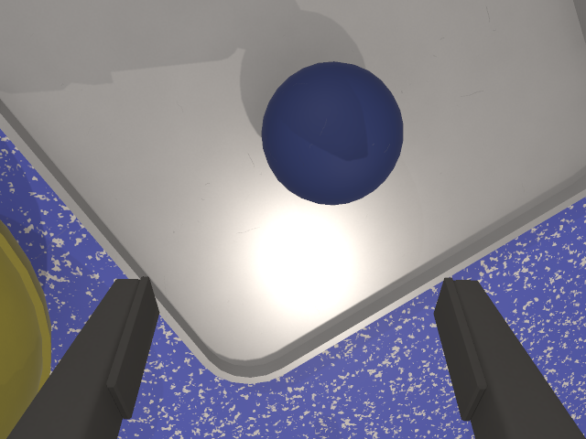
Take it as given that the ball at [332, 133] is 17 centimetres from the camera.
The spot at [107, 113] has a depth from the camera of 20.9 centimetres.
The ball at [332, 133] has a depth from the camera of 17 centimetres.
